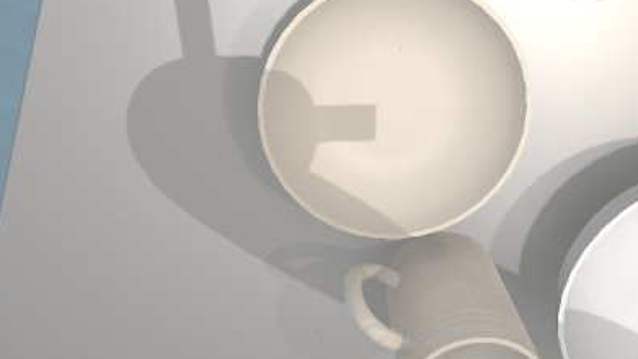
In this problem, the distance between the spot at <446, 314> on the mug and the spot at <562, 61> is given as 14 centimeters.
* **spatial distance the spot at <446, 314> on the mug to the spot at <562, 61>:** 14 centimeters
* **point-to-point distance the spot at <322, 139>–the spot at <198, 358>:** 16 centimeters
